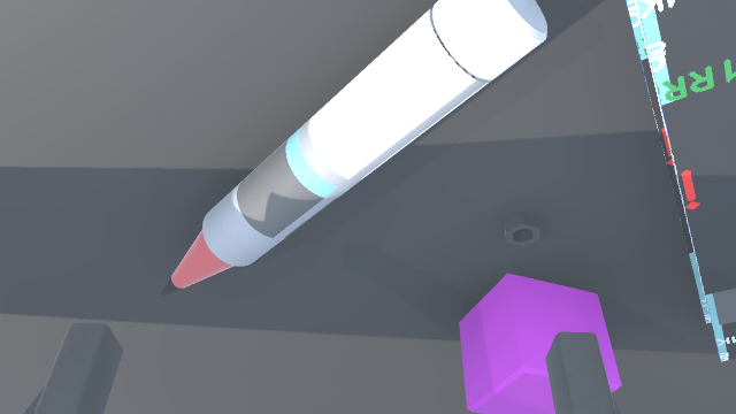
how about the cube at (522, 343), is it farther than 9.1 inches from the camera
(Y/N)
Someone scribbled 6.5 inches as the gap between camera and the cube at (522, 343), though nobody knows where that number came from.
N
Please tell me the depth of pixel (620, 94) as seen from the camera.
approx. 5.6 inches
